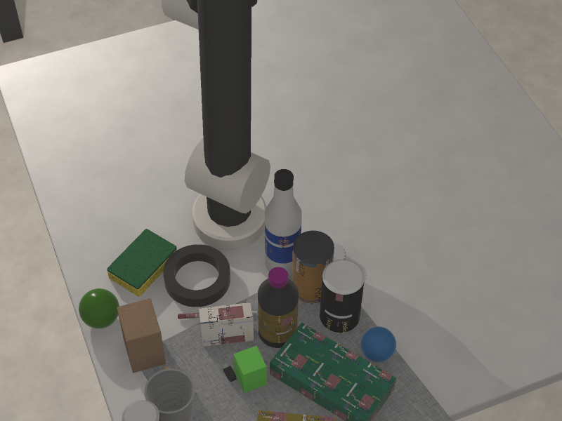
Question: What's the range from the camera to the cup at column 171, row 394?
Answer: 1.6 metres

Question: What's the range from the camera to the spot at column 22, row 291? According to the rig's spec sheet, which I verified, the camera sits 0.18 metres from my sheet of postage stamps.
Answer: 2.62 metres

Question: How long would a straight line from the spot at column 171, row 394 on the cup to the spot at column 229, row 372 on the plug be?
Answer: 0.11 metres

